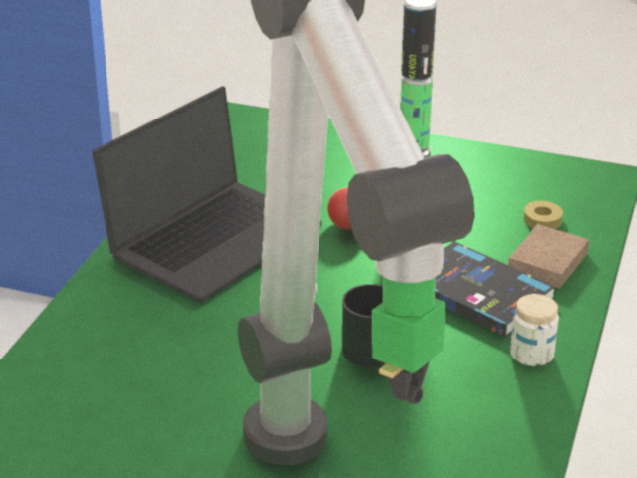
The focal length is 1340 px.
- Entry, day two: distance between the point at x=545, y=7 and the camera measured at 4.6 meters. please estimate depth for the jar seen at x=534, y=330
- 1.75 meters
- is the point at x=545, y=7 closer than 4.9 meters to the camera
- Yes
